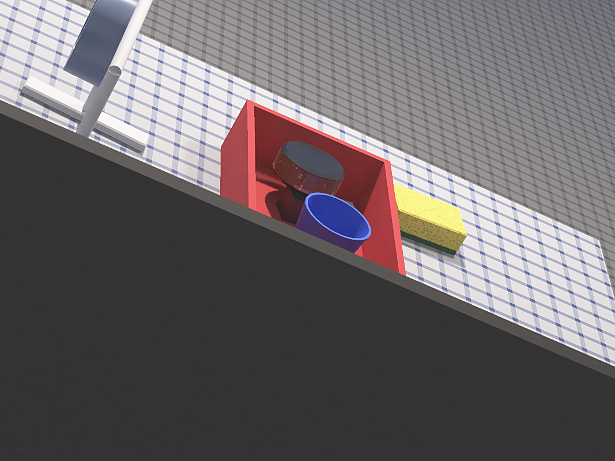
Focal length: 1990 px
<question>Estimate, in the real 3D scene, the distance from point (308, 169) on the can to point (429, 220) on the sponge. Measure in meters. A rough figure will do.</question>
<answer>About 0.2 m.</answer>
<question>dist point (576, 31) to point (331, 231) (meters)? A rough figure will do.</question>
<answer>About 3.9 m.</answer>
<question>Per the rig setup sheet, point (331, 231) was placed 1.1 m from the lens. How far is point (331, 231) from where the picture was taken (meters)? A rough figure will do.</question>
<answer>1.1 m.</answer>
